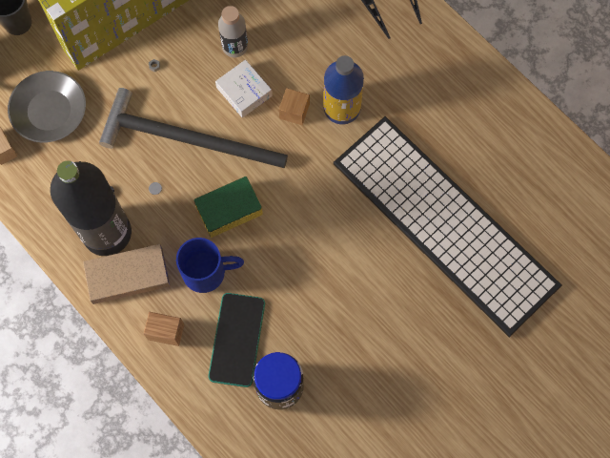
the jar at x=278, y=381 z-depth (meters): 1.66
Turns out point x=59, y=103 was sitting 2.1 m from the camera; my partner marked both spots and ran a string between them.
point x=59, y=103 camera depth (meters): 2.1
